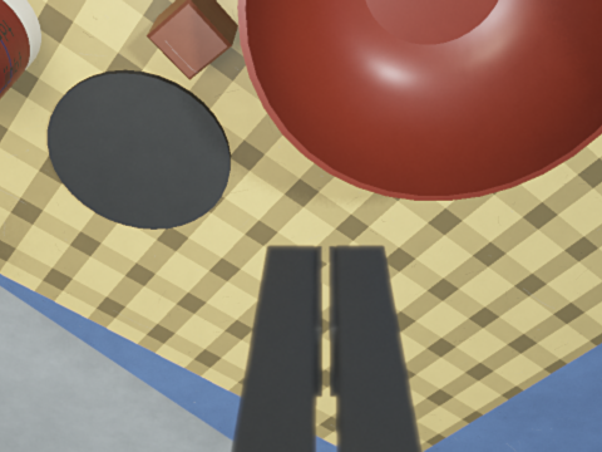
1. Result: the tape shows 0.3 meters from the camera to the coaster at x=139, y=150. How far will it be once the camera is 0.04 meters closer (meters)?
0.26 meters
